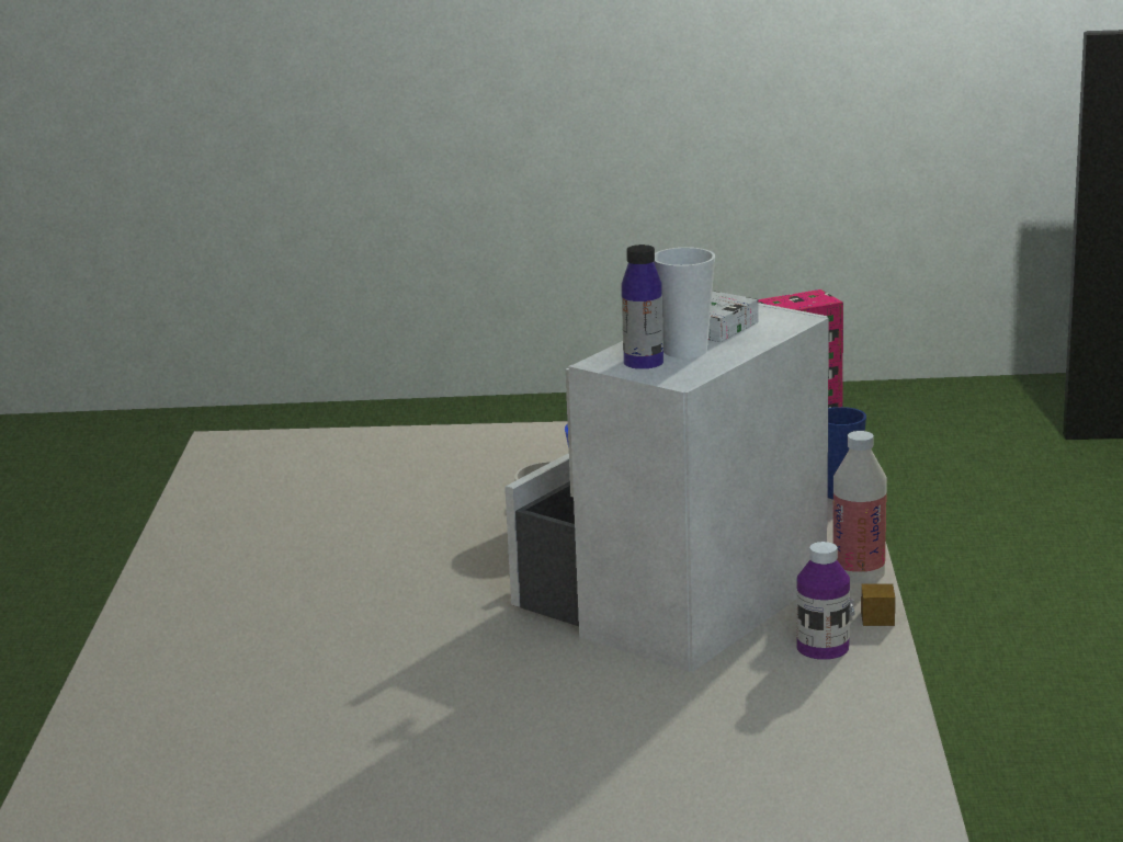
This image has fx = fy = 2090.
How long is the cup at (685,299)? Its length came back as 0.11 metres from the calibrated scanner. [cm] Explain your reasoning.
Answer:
Real size = 11.0 cm, as given
Answer: 11.0 cm
